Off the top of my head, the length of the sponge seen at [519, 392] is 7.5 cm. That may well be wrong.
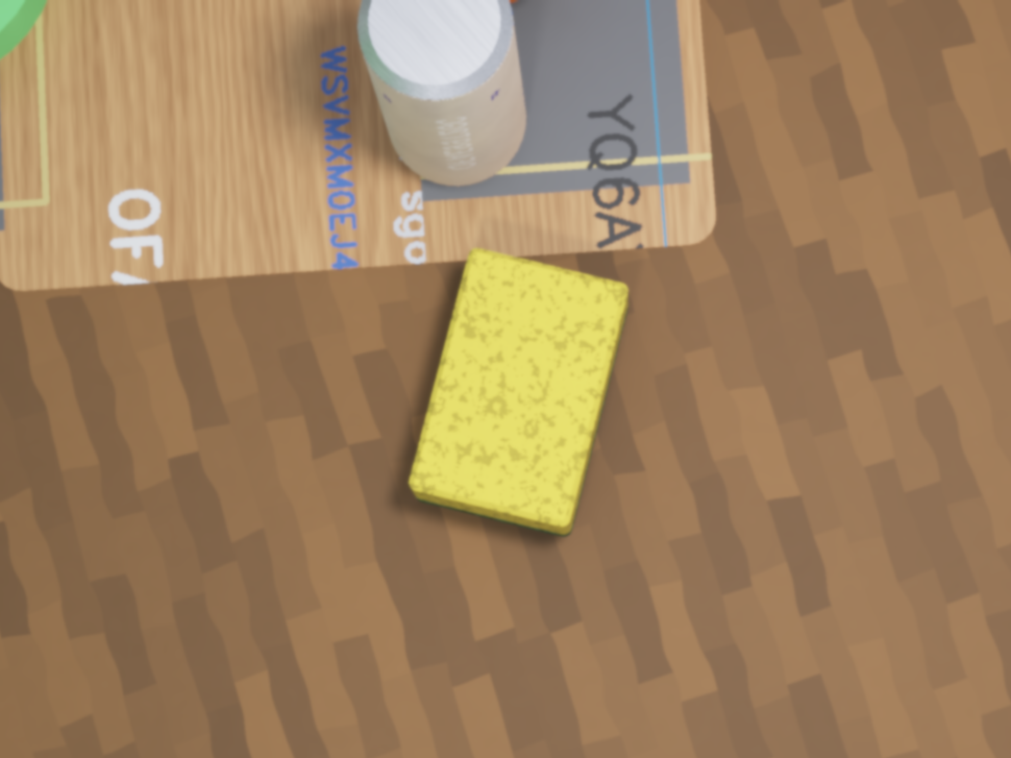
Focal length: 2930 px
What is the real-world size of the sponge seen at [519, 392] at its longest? approximately 9.6 cm
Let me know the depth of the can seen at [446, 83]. approximately 99.4 cm
